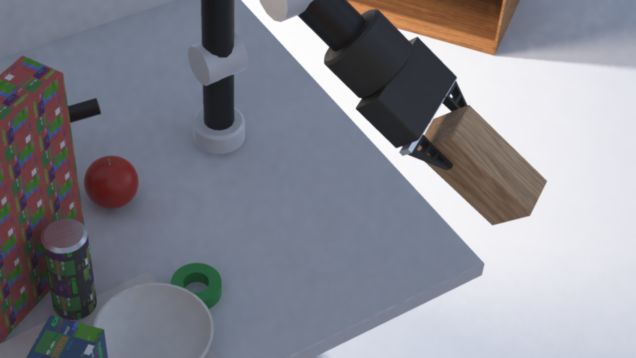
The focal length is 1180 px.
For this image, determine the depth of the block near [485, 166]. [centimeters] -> 114.2 cm
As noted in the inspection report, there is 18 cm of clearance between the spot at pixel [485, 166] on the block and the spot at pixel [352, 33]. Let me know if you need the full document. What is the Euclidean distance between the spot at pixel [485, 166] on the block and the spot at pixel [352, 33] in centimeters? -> 18 cm
